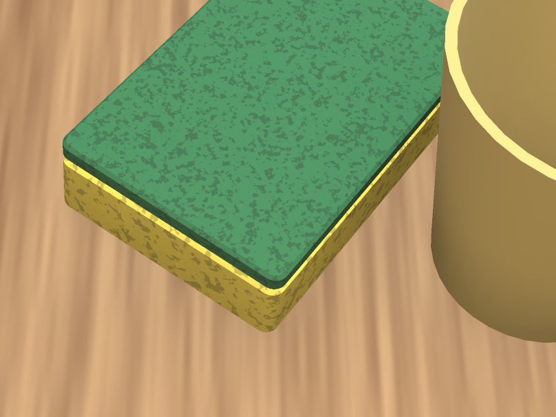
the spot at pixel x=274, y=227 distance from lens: 37 centimeters
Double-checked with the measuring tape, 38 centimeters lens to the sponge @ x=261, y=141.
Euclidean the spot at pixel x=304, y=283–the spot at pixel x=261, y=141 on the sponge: 4 centimeters
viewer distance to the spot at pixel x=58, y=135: 41 centimeters
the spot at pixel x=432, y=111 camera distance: 40 centimeters
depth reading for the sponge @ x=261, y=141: 38 centimeters
